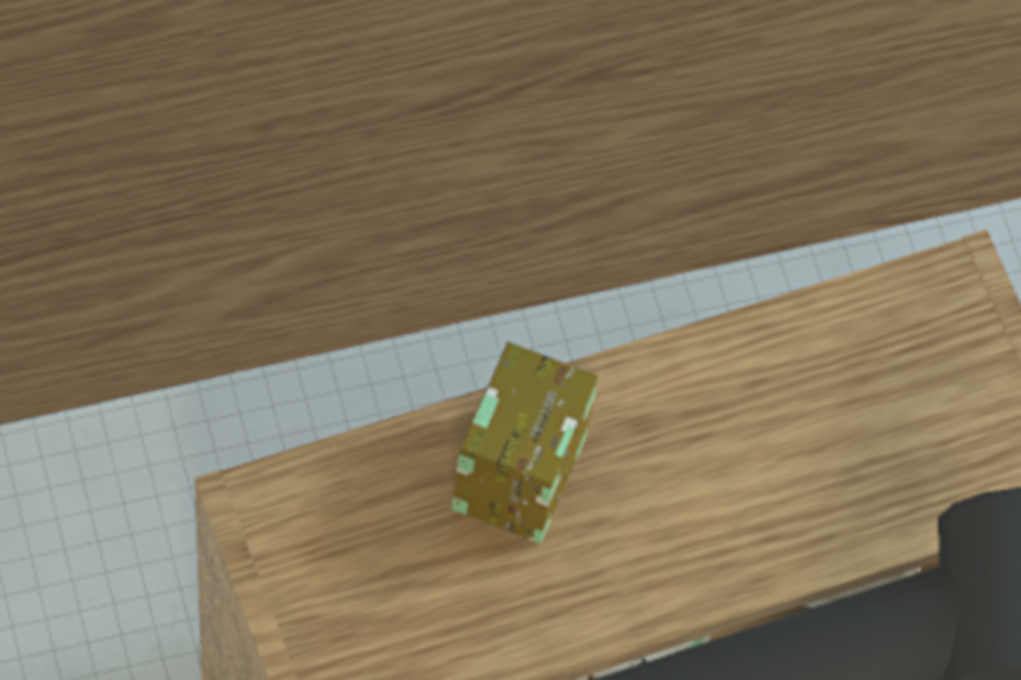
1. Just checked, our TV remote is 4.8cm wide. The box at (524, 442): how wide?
For the box at (524, 442), the width is 5cm.
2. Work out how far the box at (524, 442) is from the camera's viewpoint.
The distance from the camera to the box at (524, 442) is 178cm.
